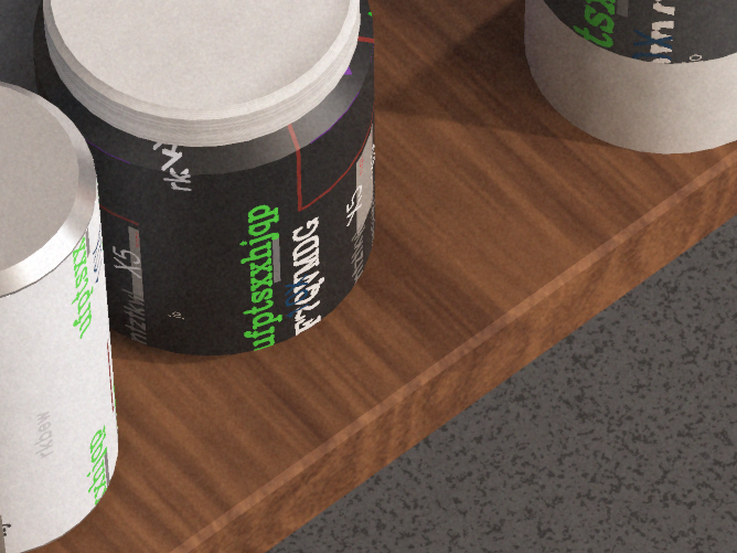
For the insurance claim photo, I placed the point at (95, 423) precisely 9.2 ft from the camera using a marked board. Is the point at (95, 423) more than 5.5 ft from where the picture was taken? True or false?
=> true
